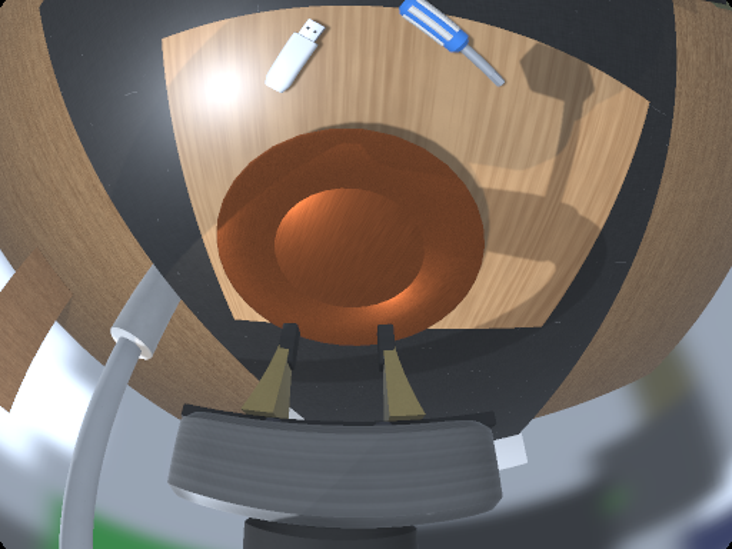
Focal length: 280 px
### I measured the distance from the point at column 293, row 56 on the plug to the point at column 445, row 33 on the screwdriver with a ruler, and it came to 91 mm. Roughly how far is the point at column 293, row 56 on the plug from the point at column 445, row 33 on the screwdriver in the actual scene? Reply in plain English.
It's 91 mm.

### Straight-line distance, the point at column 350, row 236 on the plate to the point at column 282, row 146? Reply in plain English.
Straight line: 94 mm.

